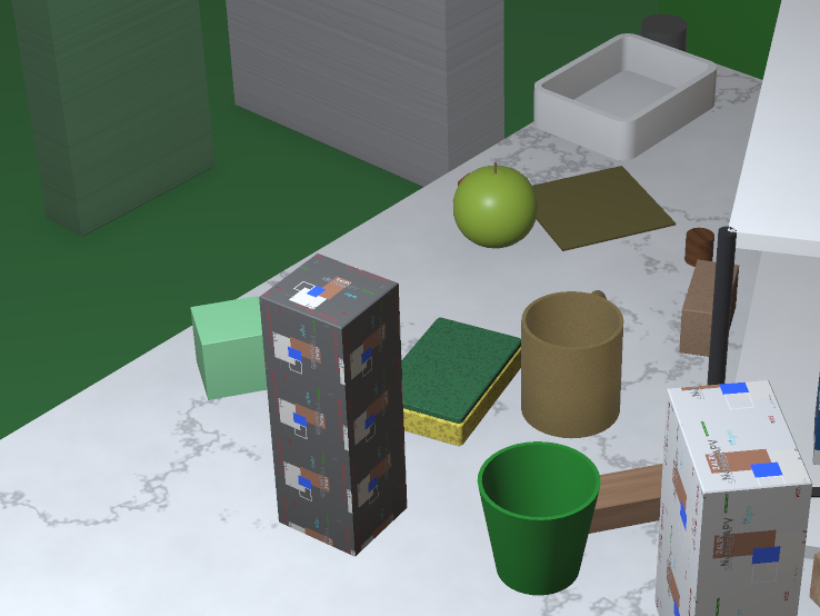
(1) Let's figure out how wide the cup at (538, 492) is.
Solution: Approximately 0.07 metres
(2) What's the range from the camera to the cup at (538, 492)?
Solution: Approximately 1.34 metres
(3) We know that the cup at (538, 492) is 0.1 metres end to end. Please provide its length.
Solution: 0.1 metres
